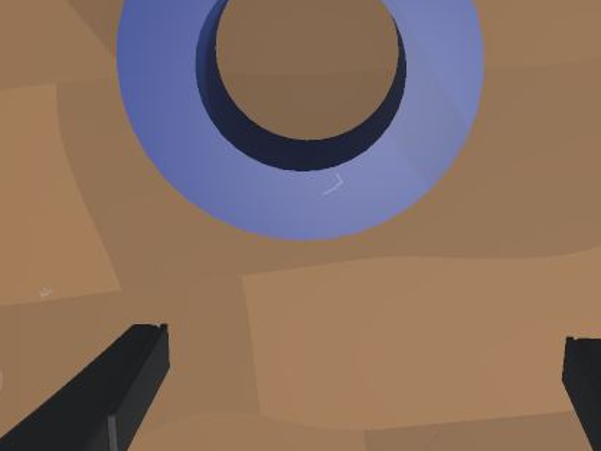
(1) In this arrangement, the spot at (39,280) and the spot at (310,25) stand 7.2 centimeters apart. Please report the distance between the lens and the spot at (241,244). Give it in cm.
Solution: approx. 14.7 centimeters
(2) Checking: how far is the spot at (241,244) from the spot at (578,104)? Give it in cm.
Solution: approx. 6.8 centimeters
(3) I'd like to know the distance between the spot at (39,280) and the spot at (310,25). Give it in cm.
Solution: 7.2 centimeters
